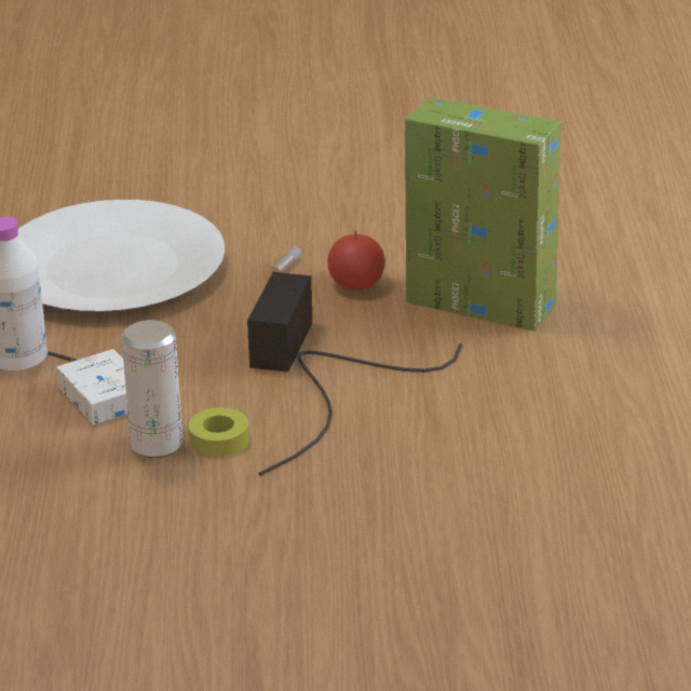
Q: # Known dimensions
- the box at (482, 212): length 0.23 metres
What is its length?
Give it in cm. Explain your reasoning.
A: Actual span ≈ 23.0 cm (from the question)
There's nothing to calculate: the length is 23.0 cm.
